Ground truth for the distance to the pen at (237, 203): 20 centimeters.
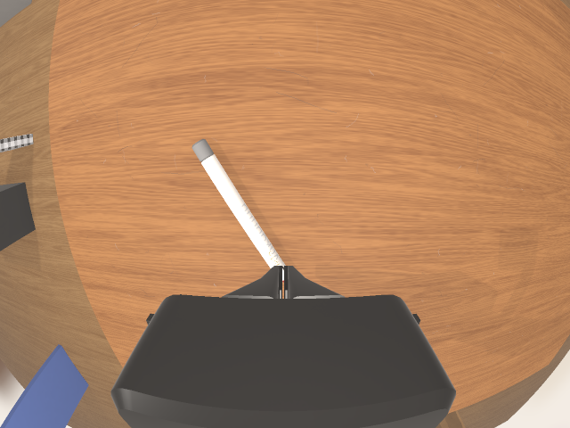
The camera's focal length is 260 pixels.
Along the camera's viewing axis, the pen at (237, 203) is 20 centimeters out.
